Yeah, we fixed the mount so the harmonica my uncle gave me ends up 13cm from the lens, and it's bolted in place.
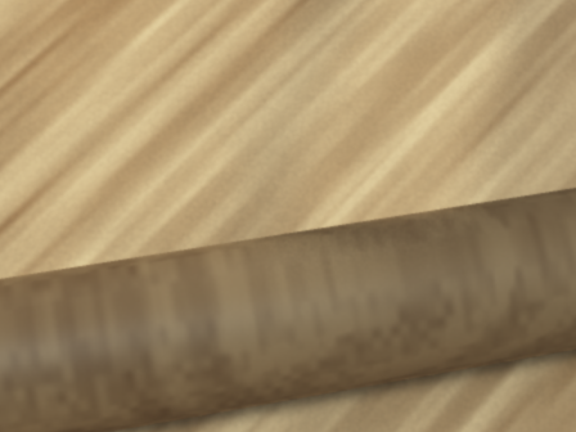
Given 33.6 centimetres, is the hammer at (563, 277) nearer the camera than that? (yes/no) Yes
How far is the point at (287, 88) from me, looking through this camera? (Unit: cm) 31.1 centimetres
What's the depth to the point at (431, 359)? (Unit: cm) 27.1 centimetres
